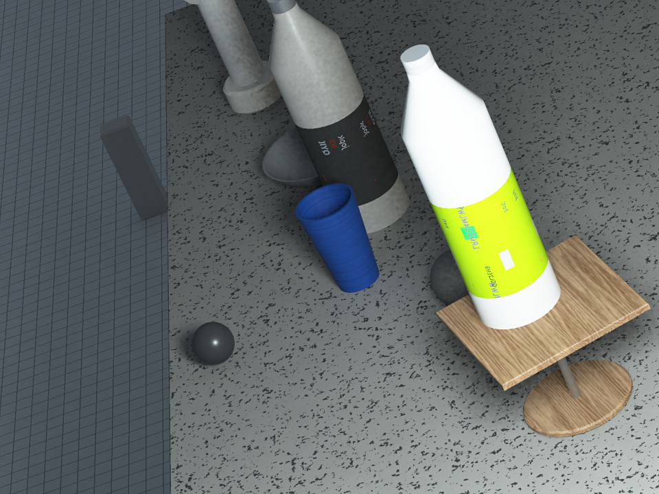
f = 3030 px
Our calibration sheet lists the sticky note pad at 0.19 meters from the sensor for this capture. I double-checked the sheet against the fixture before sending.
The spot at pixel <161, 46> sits 6.2 meters from the camera.
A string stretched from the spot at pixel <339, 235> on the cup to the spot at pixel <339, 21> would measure 0.7 meters.
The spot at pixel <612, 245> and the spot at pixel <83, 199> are 2.5 meters apart.
